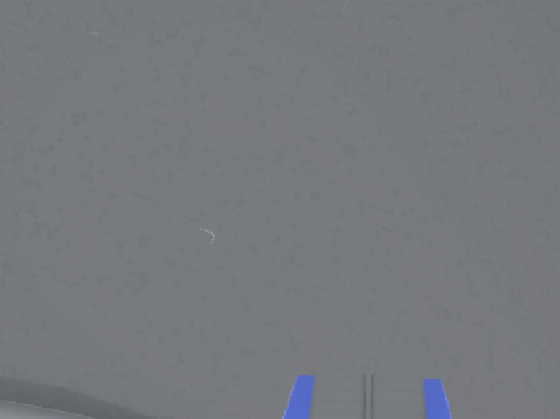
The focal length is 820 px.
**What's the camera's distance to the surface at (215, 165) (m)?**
It's 0.224 m away.

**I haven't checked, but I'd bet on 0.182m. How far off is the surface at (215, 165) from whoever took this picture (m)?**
It's 0.224 m away.

